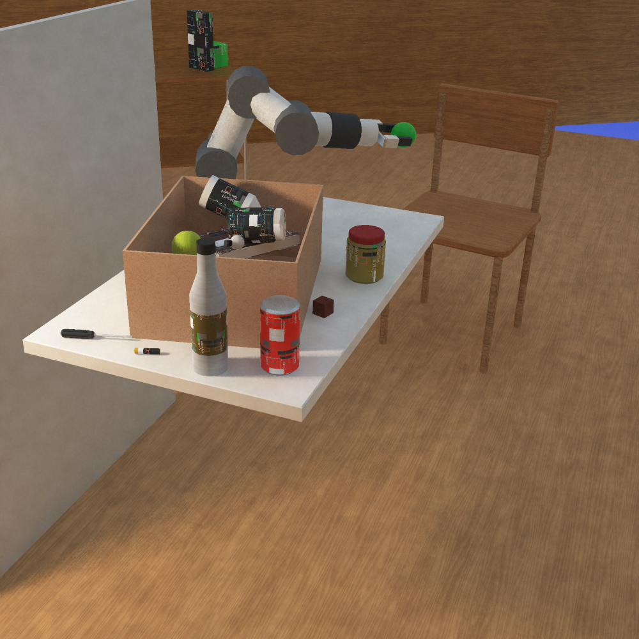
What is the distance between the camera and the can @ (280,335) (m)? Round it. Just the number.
1.4
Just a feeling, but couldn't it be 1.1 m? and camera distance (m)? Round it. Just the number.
1.4
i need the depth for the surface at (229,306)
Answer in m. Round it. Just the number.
1.5
